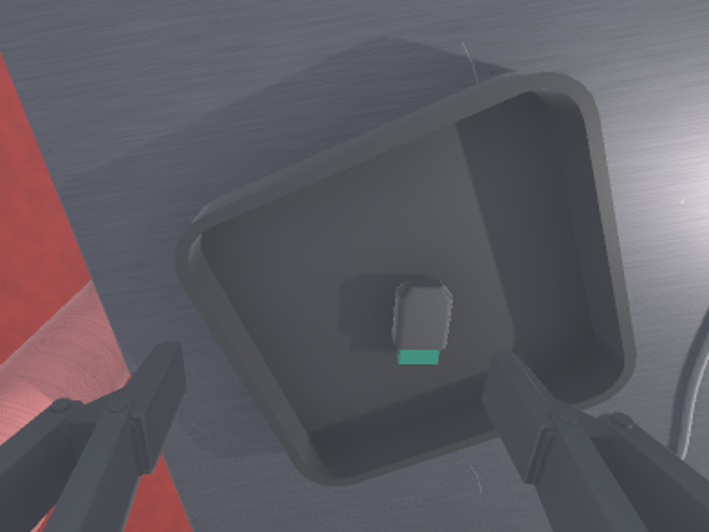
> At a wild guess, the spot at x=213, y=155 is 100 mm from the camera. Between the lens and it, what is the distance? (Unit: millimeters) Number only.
189
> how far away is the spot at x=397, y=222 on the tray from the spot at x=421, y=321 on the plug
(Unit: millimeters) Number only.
52
